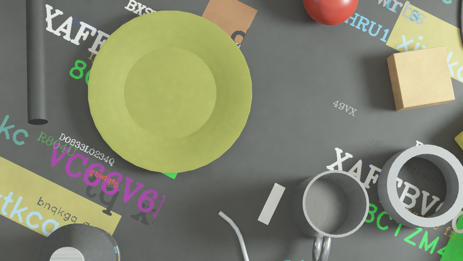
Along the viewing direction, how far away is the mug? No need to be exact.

117 centimetres.

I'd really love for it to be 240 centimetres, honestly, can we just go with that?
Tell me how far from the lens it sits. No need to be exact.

117 centimetres.

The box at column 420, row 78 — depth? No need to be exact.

117 centimetres.

